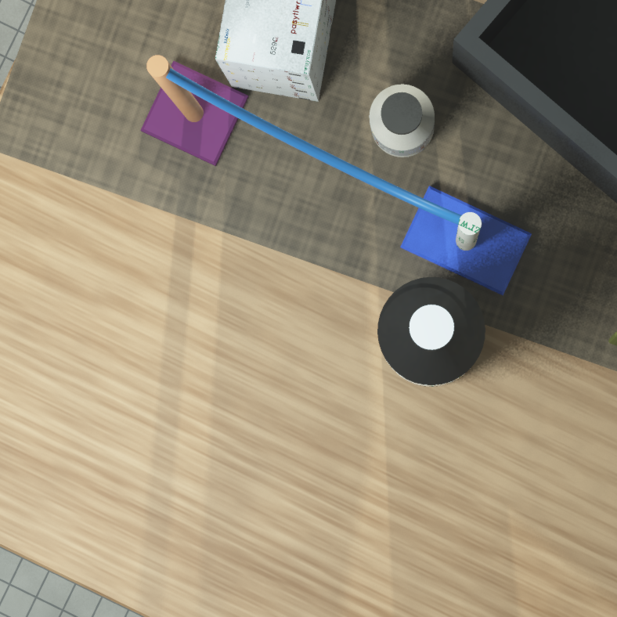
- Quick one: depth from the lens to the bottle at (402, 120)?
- about 2.57 m
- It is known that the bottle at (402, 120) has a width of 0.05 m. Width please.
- 0.05 m
